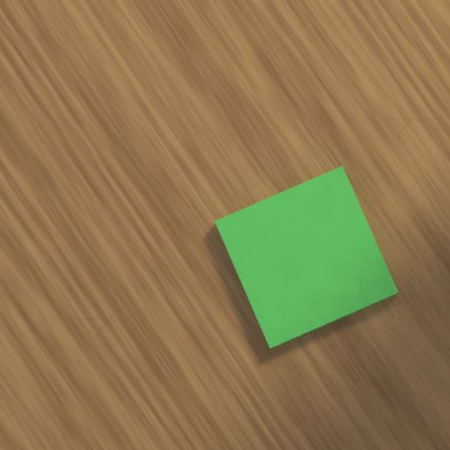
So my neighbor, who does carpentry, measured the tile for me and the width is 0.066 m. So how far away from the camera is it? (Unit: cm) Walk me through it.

Physical span ≈ 6.6 cm (as stated)
Edges: (242, 285), (370, 229)
Apparent span = √((370 − 242)² + (285 − 229)²) = 140 px
Focal length ≈ 2420 px
Depth = focal length × physical span / apparent span = 2420 × 6.6 / 140 = 114.1 cm
